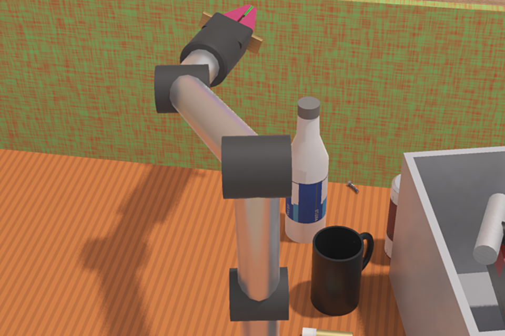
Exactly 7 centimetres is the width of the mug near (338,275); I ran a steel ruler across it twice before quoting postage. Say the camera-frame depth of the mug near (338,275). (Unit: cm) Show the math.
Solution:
True size = 7.0 cm (given)
Edge pixels: (311, 264), (361, 277)
Size in the image = sqrt((361 - 311)^2 + (277 - 264)^2) = 52 px
Focal length ≈ 850 px
Distance from the camera = focal length * true size / size in the image = 850 * 7.0 / 52 = 114.4 cm
